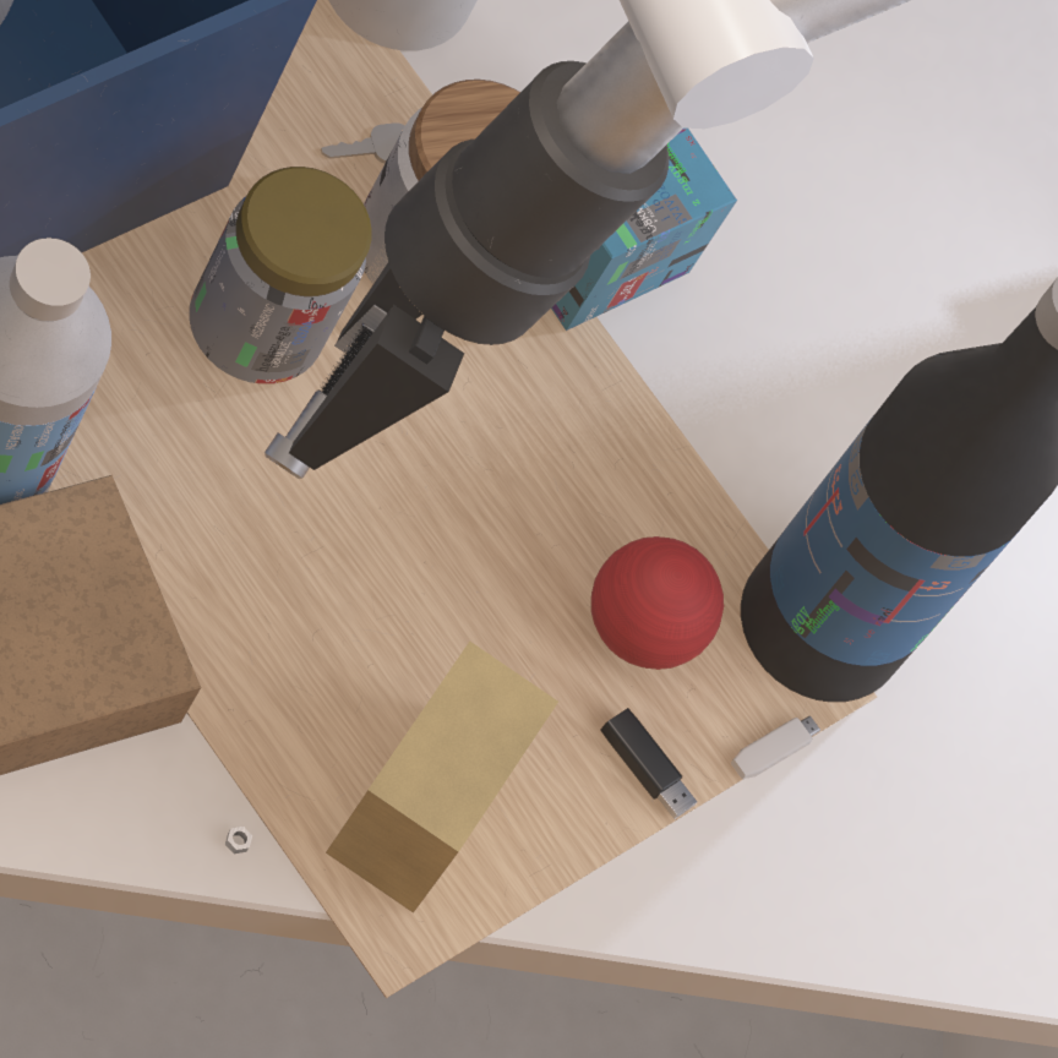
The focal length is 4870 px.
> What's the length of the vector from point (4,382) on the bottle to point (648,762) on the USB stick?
The Euclidean distance from point (4,382) on the bottle to point (648,762) on the USB stick measures 0.33 m.
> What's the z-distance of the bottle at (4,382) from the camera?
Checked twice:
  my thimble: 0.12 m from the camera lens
The distance between the lens and the bottle at (4,382) is 1.94 m.
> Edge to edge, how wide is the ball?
Width-wise, the ball comes in at 0.06 m.
